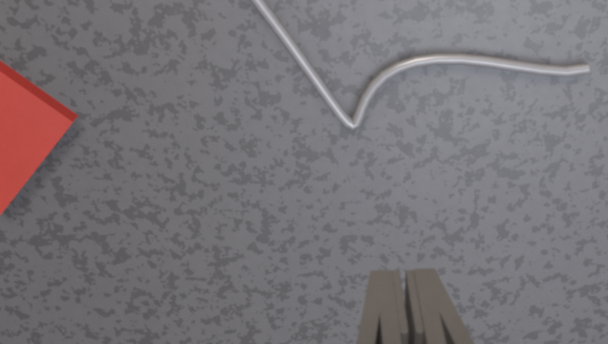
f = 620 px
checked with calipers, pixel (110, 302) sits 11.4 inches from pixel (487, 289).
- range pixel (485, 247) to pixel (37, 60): 12.8 inches
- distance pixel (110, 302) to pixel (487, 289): 11.4 inches
